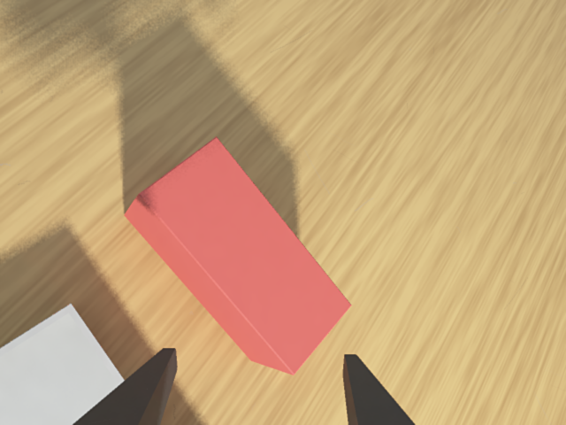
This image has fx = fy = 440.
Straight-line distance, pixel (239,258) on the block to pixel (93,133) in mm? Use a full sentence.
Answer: Between pixel (239,258) on the block and pixel (93,133), the distance is 110 mm.
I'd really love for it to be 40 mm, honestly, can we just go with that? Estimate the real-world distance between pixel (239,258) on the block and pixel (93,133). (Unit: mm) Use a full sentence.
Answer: Measured in 3D, the distance from pixel (239,258) on the block to pixel (93,133) is 110 mm.
